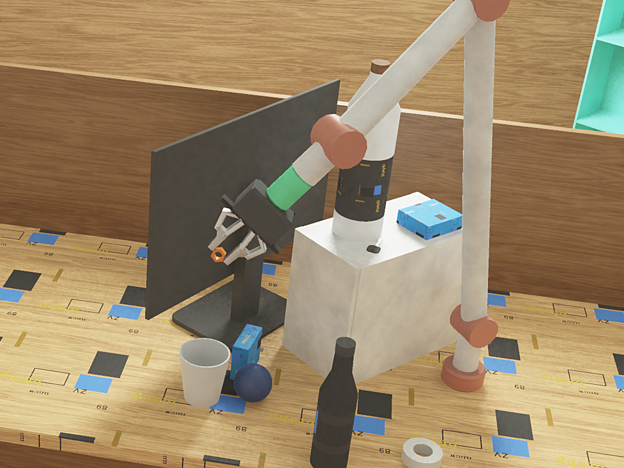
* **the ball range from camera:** 1.8m
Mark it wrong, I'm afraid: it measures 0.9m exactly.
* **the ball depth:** 0.9m
